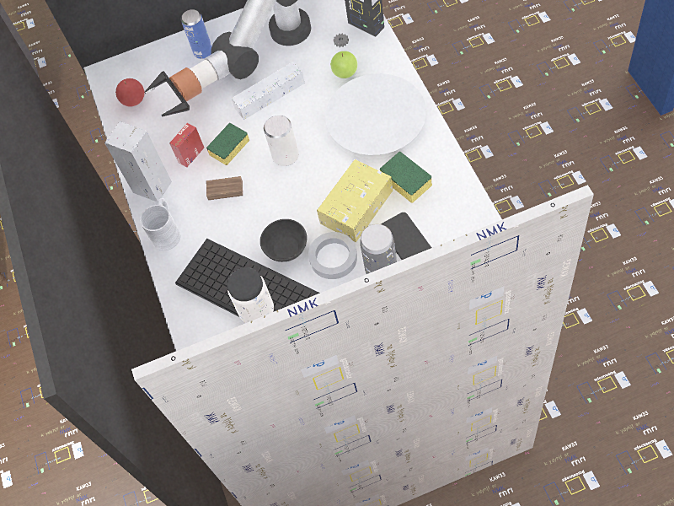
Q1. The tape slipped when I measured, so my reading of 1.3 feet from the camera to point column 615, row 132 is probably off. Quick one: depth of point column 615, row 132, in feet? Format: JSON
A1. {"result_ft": 10.7}

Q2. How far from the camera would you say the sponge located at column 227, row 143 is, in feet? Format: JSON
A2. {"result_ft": 7.3}

